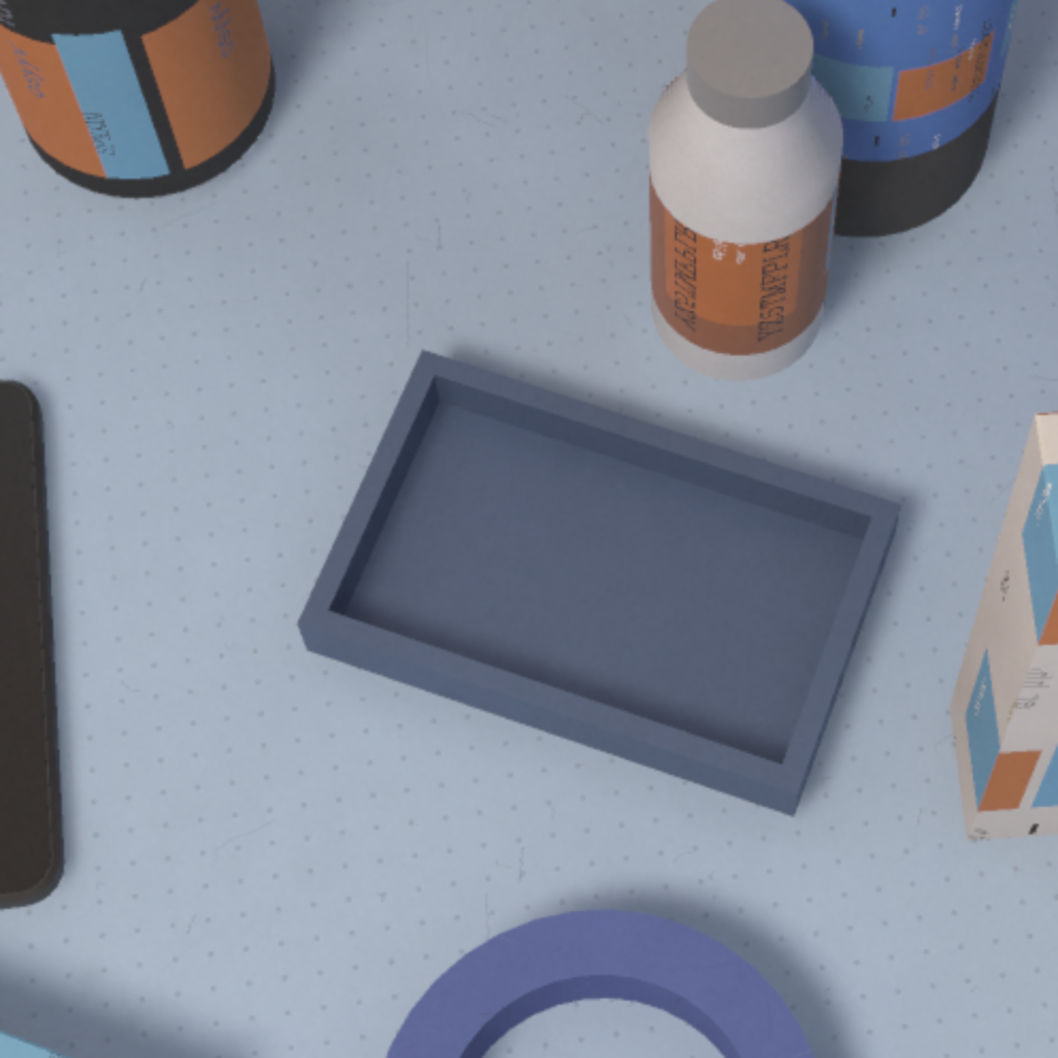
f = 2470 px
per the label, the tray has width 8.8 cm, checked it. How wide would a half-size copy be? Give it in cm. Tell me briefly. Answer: It works out to 4.4 cm.
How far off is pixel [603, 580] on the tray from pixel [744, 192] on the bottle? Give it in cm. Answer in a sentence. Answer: Measured in 3D, the distance from pixel [744, 192] on the bottle to pixel [603, 580] on the tray is 11.7 cm.
